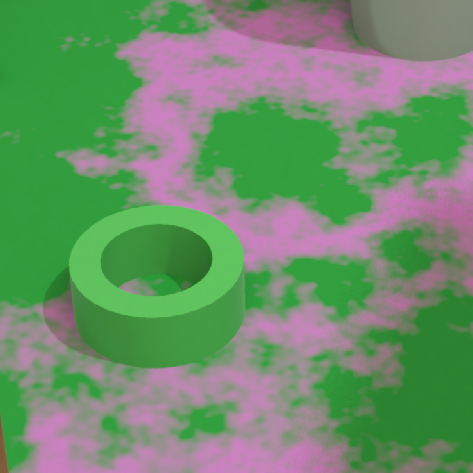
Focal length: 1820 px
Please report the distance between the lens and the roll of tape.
49.8 centimetres
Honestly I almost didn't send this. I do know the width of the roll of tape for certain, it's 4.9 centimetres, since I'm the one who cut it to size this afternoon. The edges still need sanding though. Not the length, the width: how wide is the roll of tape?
4.9 centimetres
